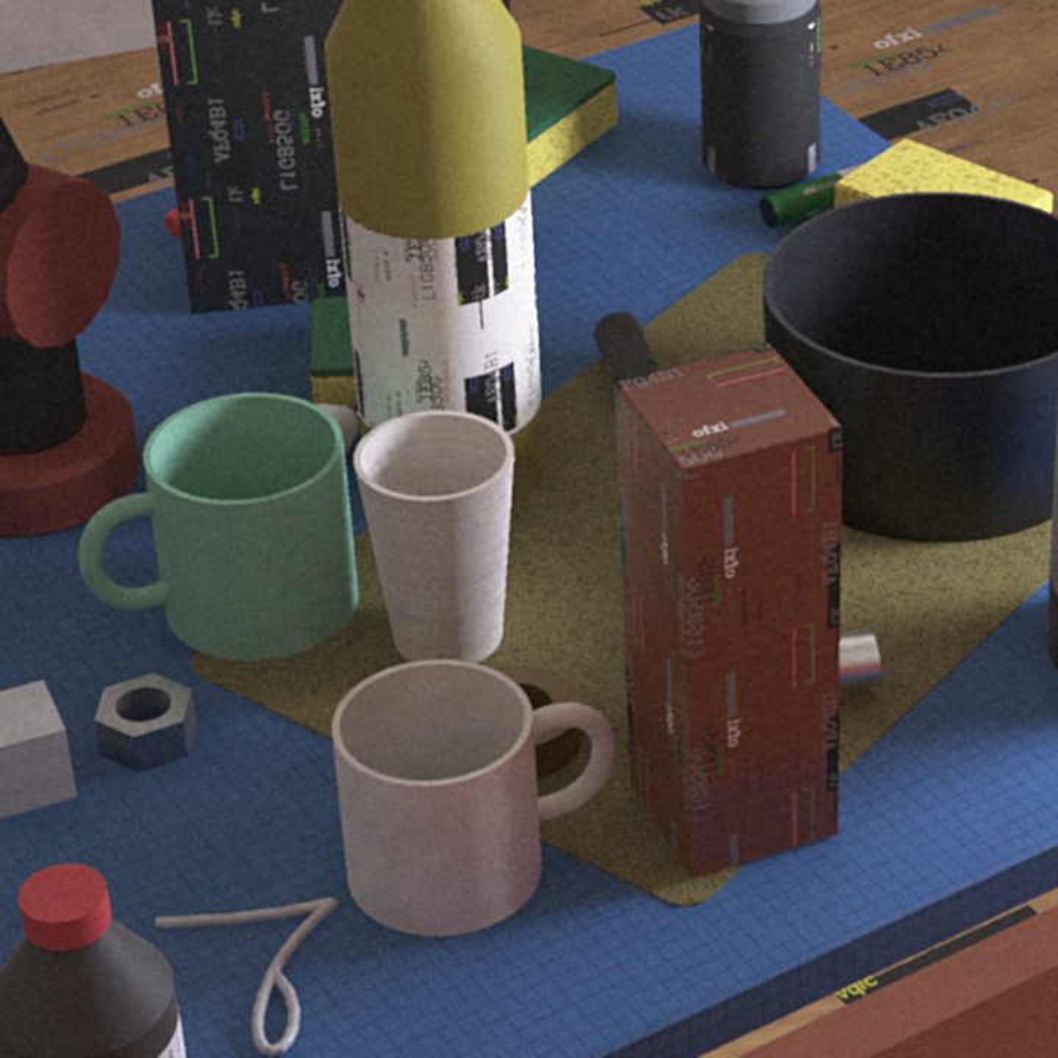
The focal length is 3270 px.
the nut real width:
0.04 m
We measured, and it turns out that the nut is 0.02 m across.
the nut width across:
0.02 m
